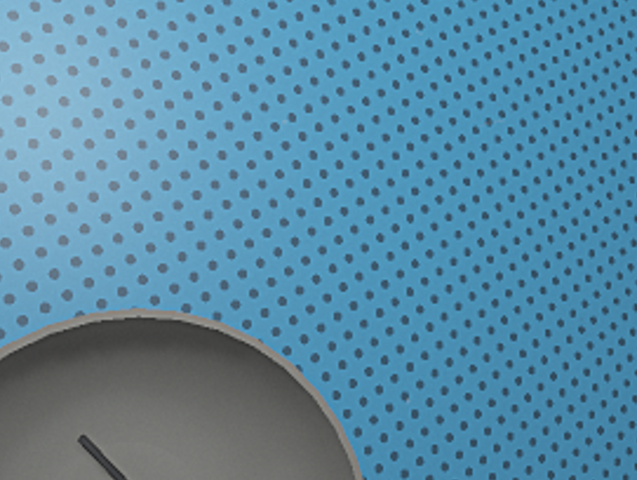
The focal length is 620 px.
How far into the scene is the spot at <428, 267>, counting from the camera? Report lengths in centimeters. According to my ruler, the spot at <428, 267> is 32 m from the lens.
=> That 32 m doesn't fit this picture. I'd estimate 32 cm.
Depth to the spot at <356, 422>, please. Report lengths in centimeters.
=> approximately 28.8 cm
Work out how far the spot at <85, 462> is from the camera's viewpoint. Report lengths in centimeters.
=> approximately 22.8 cm
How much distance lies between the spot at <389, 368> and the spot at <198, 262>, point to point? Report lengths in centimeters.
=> approximately 10.6 cm
